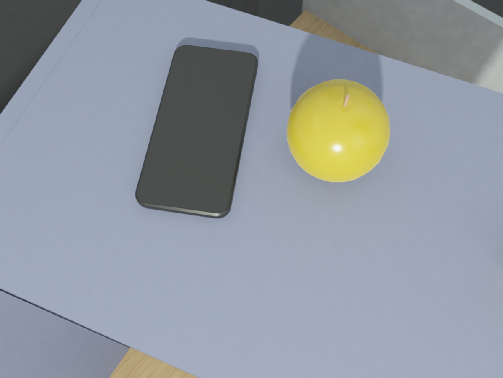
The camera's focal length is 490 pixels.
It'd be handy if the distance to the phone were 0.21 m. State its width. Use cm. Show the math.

Distance ≈ 36.4 cm
Opposite edges: (154, 122), (244, 139)
Size in pixels = √((244 - 154)² + (139 - 122)²) = 92 px
Real size = distance × size in pixels / focal length = 36.4 × 92 / 490 = 6.8 cm
